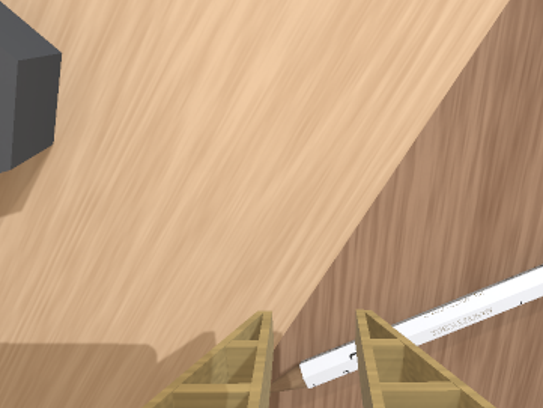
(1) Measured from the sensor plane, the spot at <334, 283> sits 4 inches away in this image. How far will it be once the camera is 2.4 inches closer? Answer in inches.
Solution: 1.6 inches
